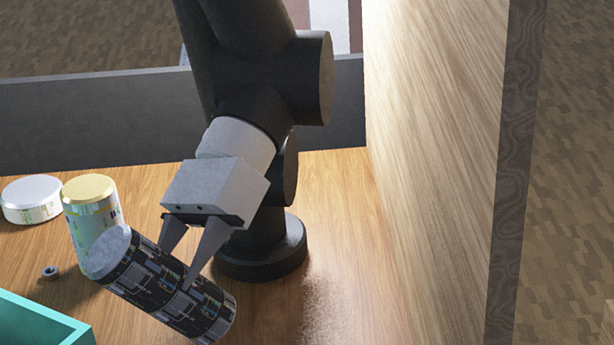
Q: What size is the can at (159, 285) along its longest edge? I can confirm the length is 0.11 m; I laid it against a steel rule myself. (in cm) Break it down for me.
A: True size: about 11.0 cm (from the question)
There's nothing to calculate: the length is 11.0 cm.
